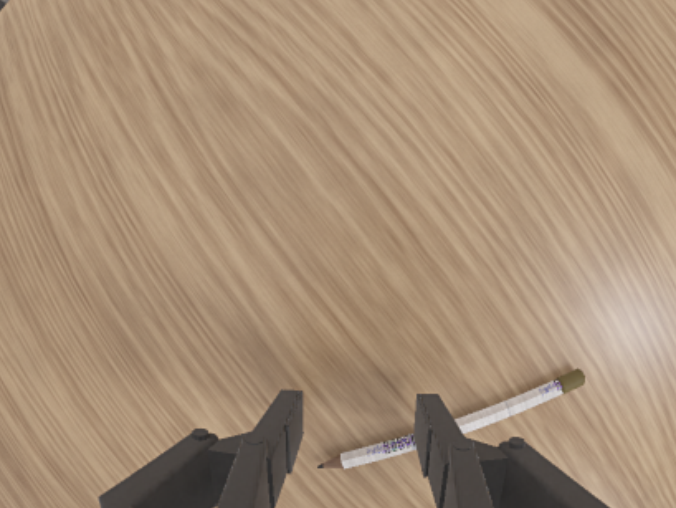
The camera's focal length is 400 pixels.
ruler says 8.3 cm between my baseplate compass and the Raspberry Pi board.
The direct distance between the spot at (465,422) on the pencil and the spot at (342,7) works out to 17.5 cm.
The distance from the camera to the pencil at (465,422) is 14.3 cm.
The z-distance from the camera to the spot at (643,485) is 14.3 cm.
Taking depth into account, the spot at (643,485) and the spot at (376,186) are 20.5 cm apart.
